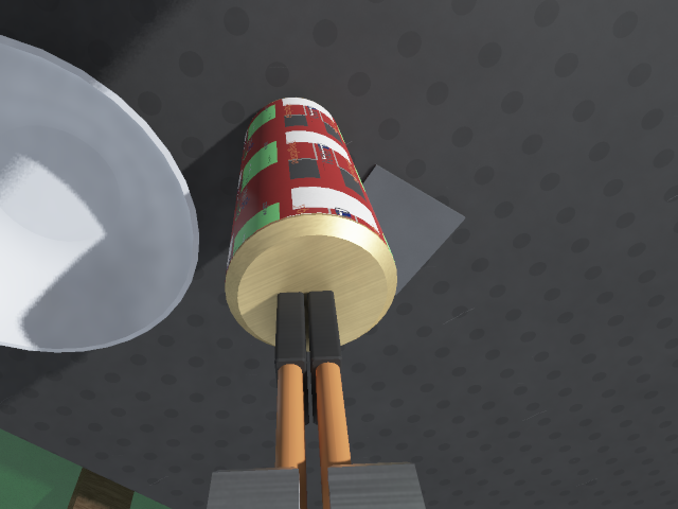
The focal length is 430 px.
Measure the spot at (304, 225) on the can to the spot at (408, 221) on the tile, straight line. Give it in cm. roughly 16.7 cm
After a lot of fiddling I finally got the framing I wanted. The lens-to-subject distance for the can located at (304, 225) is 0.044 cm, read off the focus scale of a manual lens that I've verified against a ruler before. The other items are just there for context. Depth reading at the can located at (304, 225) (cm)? It looks closer to 11.6 cm, so I'd double-check that 0.044 cm.
